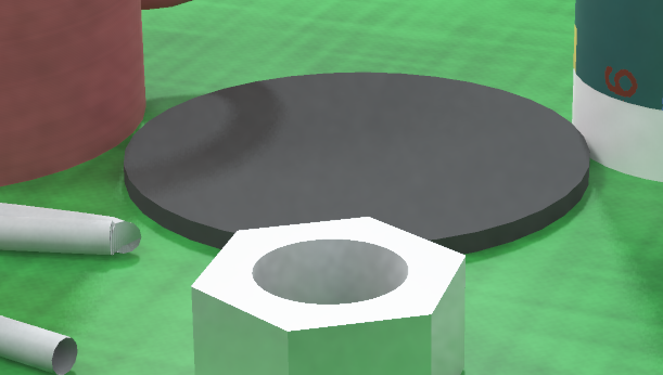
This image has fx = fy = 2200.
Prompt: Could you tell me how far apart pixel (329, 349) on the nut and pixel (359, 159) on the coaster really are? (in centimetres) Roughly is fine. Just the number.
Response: 11

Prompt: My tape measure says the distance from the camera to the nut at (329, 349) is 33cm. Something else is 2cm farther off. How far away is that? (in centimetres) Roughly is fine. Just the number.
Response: 35

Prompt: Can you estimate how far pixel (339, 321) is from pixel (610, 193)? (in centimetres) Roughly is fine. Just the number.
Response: 11

